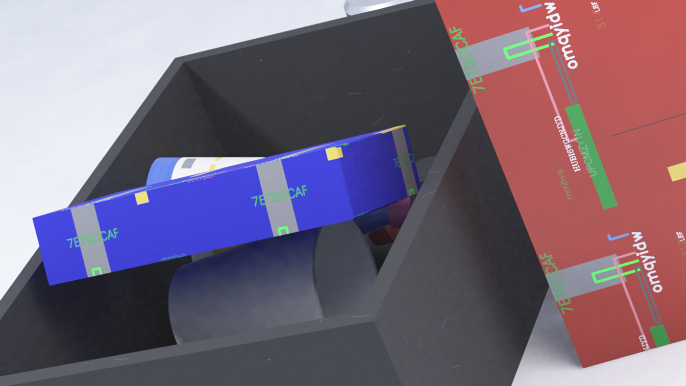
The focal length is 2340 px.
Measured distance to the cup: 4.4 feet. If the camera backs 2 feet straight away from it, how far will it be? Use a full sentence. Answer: That would be 6.4 feet.
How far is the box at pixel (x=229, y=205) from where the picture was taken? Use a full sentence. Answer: The z-distance from the camera to the box at pixel (x=229, y=205) is 4.2 feet.
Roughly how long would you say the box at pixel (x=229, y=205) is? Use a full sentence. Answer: The true length of the box at pixel (x=229, y=205), not its pixel size, is 0.7 feet.
